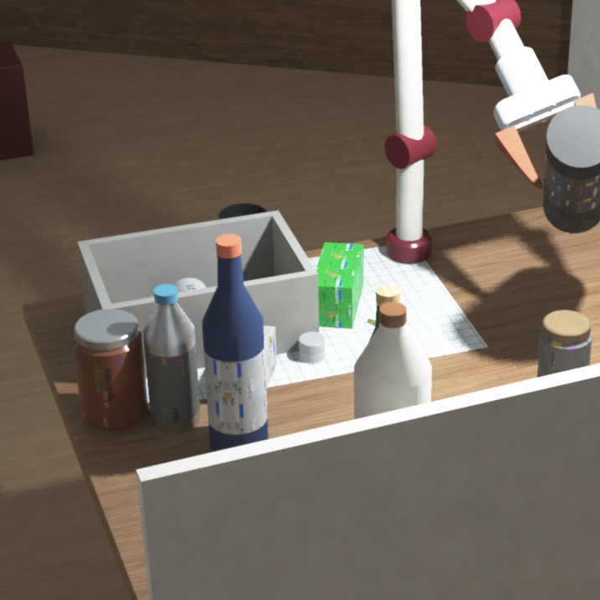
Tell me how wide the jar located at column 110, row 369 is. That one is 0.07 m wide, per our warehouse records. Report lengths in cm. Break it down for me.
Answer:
Physical size ≈ 7.0 cm (as stated)
There's nothing to calculate: the width is 7.0 cm.
